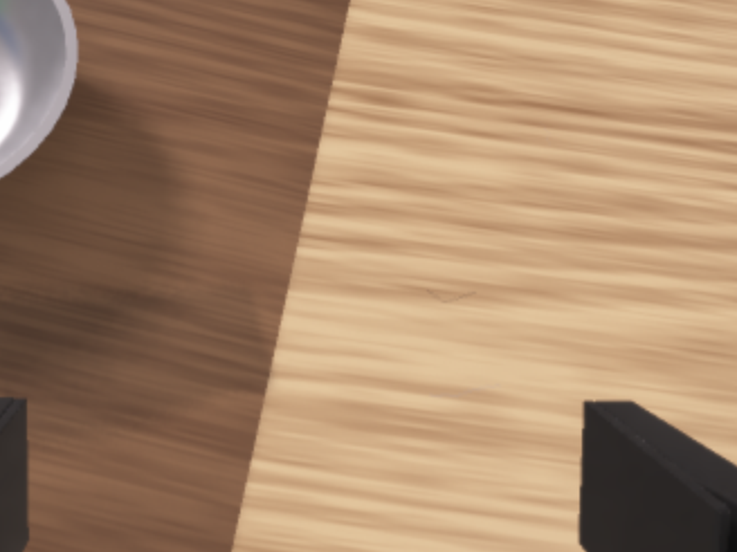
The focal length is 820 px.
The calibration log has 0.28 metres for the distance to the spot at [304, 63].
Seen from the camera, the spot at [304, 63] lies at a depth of 0.28 metres.
